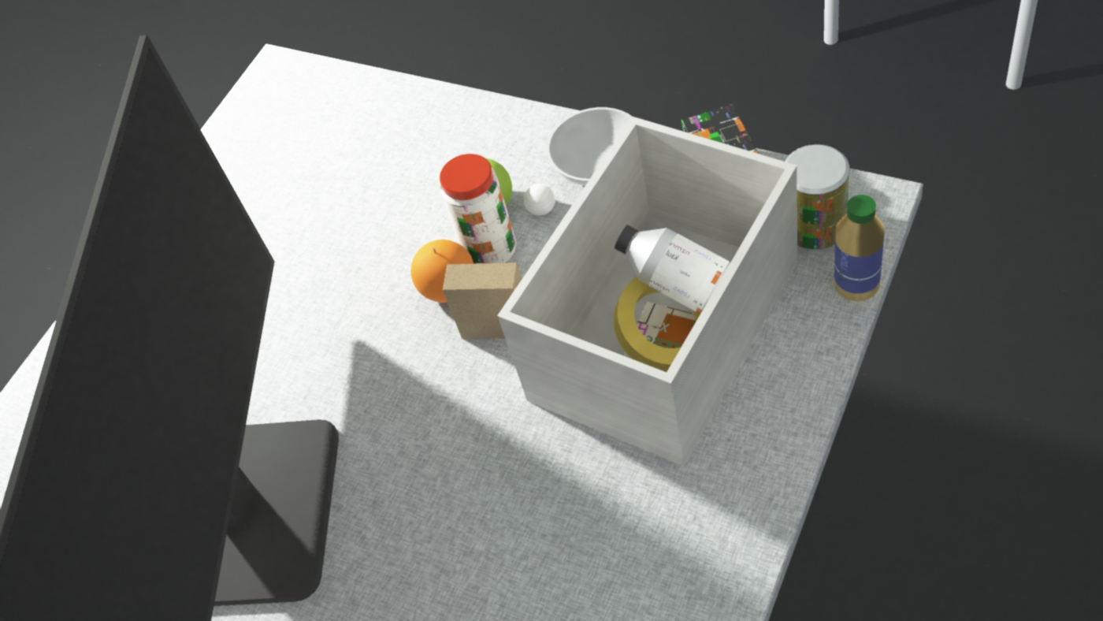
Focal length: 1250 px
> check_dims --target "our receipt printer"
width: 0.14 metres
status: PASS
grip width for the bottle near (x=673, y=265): 0.06 metres
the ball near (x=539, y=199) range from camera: 1.55 metres
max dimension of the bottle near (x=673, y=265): 0.12 metres
